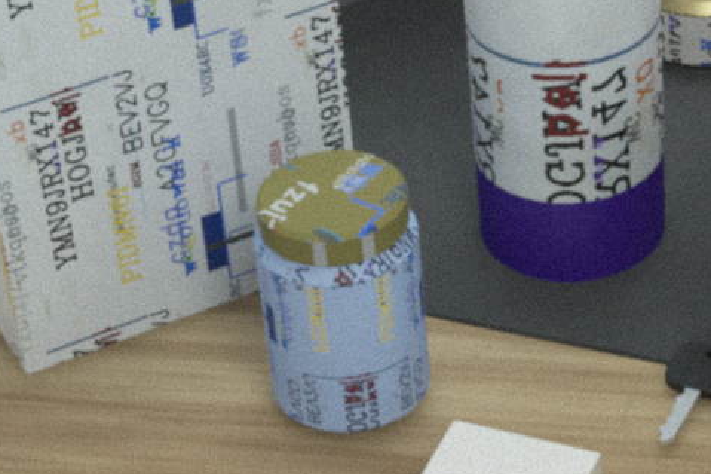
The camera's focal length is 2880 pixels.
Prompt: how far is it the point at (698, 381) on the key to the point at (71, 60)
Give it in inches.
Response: 10.5 in

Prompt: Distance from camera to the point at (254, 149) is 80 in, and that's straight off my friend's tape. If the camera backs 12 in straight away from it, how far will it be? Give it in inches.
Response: 92 in

